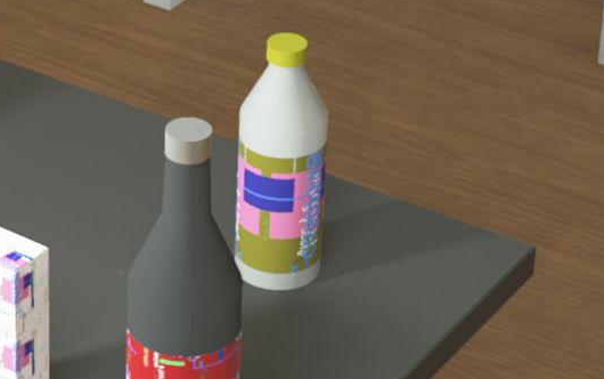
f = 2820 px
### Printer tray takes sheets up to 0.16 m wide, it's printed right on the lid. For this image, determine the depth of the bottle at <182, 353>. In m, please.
1.85

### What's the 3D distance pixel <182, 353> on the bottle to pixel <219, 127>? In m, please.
2.04

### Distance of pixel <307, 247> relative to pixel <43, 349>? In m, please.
0.28

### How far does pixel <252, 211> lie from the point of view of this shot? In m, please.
2.16

